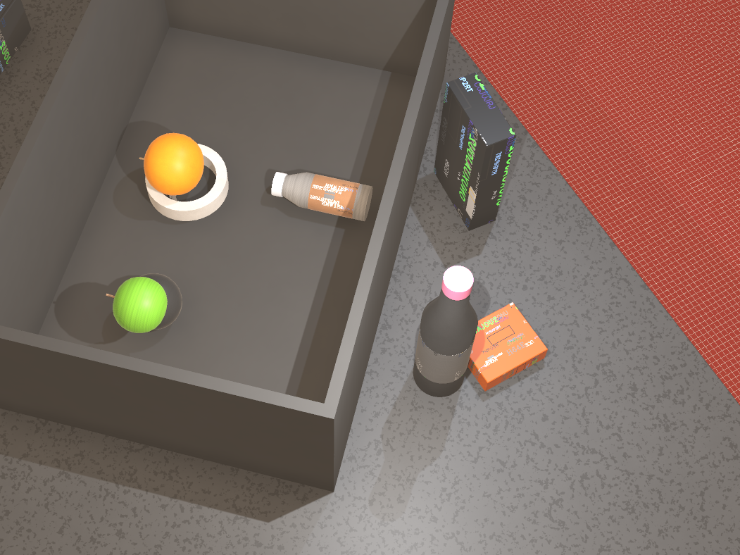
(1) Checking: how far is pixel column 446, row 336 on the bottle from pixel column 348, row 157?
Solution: around 373 millimeters
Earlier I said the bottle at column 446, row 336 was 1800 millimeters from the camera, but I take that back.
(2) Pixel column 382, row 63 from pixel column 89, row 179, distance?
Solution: around 423 millimeters
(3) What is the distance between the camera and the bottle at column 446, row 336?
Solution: around 1157 millimeters
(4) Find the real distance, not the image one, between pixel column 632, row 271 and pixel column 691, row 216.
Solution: around 1004 millimeters
